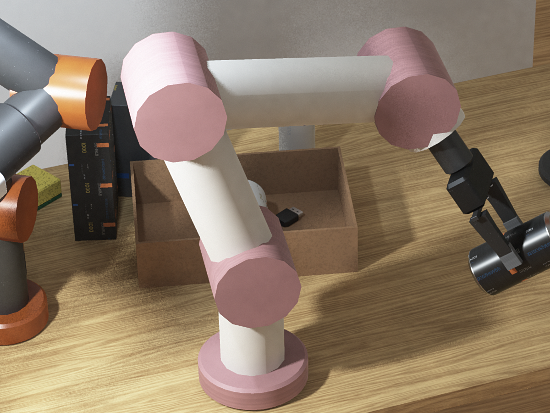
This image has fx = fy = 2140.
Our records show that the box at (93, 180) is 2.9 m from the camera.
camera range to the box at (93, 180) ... 2.9 m
